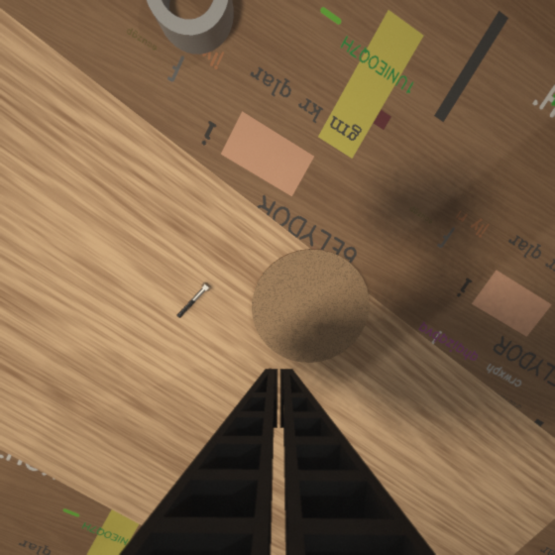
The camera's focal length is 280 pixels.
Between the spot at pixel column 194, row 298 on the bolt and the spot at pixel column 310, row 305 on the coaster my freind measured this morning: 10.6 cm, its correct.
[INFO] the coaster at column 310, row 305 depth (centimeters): 25.9
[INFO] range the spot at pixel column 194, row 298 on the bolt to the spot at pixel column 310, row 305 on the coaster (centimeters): 10.6
